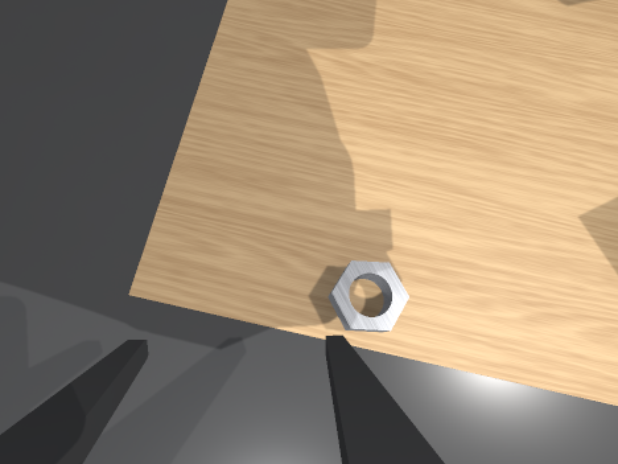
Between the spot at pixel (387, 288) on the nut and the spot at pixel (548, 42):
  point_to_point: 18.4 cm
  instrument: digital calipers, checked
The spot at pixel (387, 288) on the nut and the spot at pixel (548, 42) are 18.4 cm apart.
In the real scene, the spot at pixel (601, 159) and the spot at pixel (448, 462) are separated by 17.5 cm, point to point.
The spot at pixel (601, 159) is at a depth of 22.8 cm.
